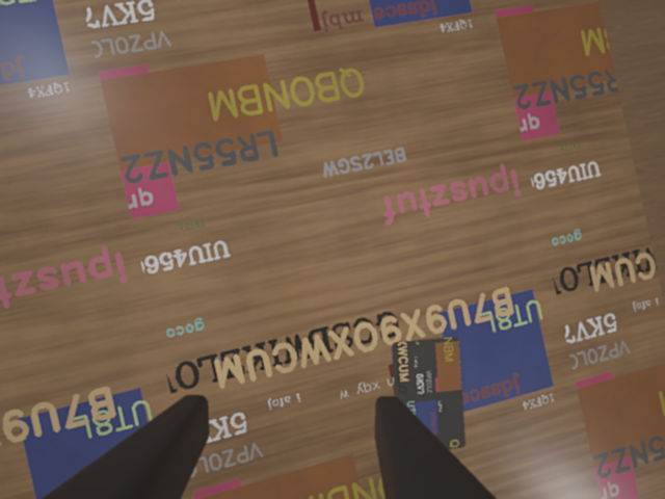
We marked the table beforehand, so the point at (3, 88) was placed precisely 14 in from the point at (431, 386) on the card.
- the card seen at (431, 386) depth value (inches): 12
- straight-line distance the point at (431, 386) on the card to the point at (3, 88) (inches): 14
